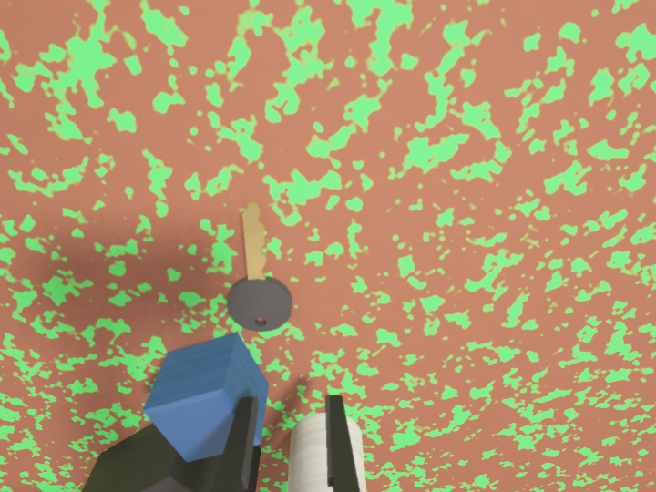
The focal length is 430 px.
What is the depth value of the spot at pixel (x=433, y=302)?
Approximately 14.8 cm.
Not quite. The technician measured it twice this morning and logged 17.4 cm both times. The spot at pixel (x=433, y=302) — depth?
Using the given value, 17.4 cm.
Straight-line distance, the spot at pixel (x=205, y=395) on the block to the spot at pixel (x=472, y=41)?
It comes to 14.6 cm.
